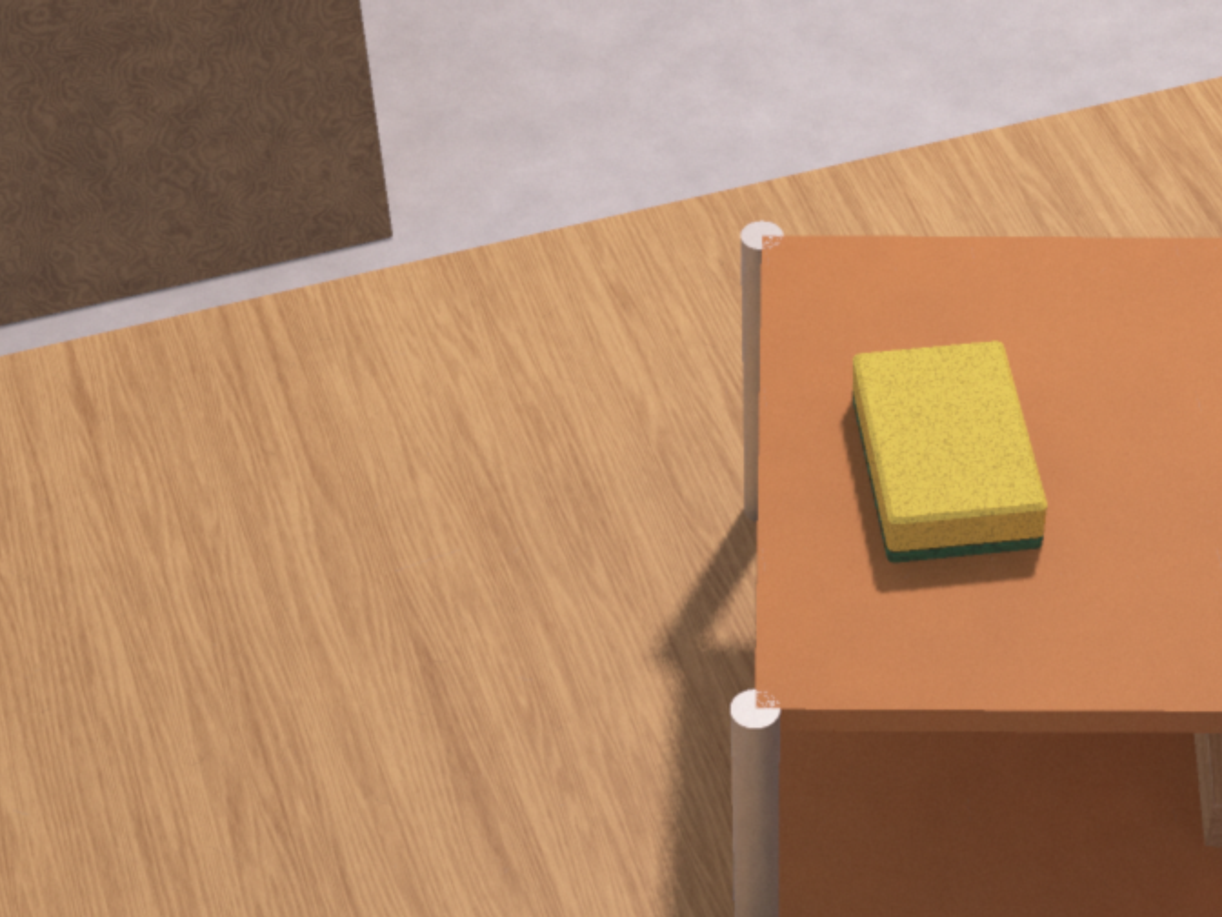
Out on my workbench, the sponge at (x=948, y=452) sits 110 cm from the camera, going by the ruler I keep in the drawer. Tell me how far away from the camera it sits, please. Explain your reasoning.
Depth = 110.0 cm (from the question)
So the depth is 110.0 cm.
